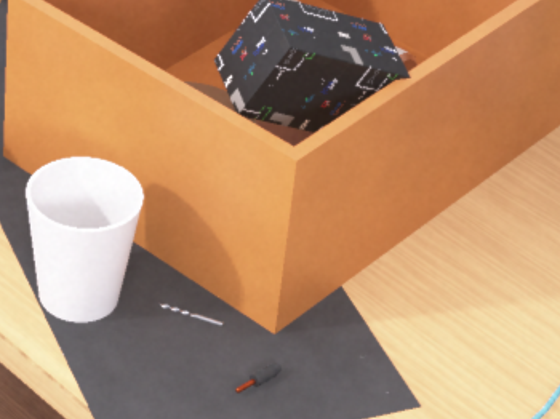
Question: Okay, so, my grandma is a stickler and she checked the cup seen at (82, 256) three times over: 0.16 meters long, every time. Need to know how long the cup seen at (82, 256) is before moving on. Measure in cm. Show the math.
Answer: Actual size ≈ 16.0 cm (given)
So the length is 16.0 cm.
